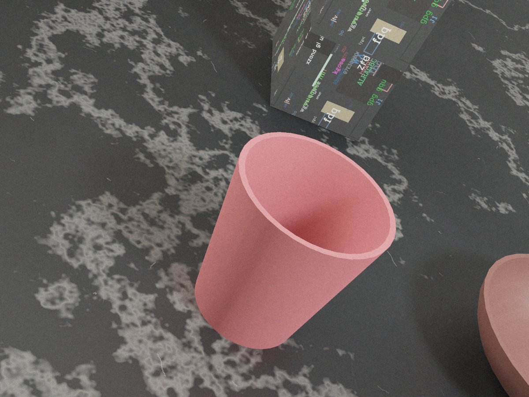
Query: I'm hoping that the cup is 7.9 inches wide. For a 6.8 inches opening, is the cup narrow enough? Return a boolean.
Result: true
